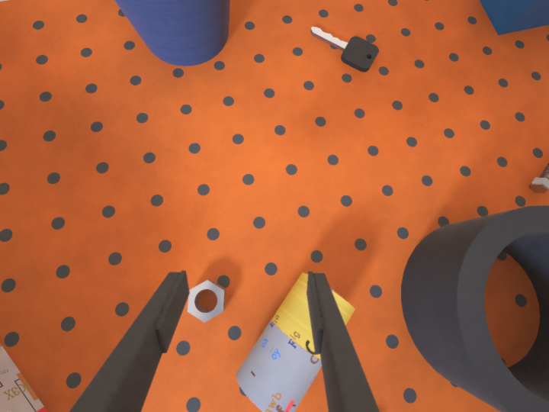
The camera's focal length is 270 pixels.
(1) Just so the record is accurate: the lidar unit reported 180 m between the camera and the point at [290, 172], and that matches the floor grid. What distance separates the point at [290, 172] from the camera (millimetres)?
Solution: About 179 millimeters, going by the photo. Is 180 m a typo?
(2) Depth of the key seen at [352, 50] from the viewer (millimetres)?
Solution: About 199 millimeters.
